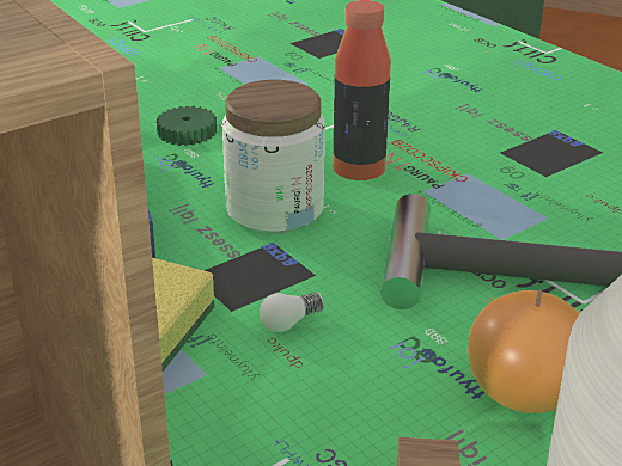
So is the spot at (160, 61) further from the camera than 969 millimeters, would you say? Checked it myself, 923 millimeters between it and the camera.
no

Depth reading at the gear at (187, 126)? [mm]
The depth is 785 millimeters.

